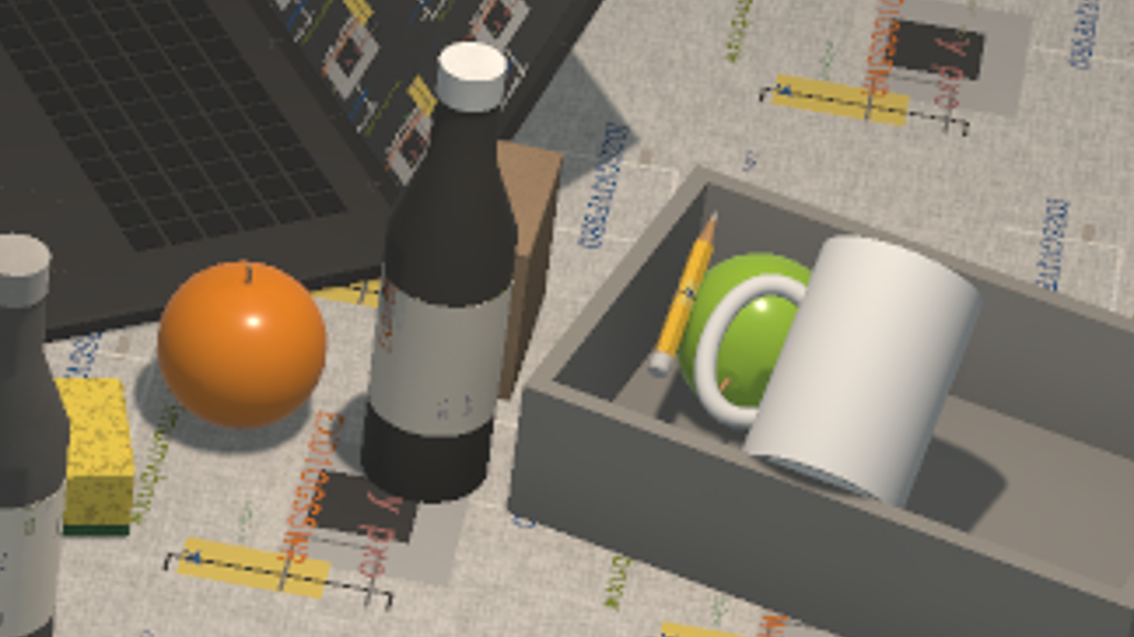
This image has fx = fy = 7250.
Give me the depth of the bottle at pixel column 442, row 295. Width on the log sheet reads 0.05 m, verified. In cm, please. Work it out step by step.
True size = 5.0 cm, as given
Edges: (382, 264), (510, 280)
Apparent size = √((510 − 382)² + (280 − 264)²) = 129 px
Depth = focal length × true size ÷ apparent size = 7250 × 5.0 ÷ 129 = 281.0 cm
